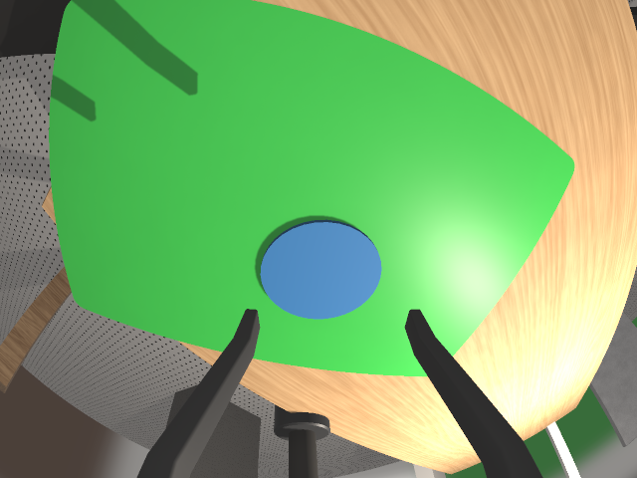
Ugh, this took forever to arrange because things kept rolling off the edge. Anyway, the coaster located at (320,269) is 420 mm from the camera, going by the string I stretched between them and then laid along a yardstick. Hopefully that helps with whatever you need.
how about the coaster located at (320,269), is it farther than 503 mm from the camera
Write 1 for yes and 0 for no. 0
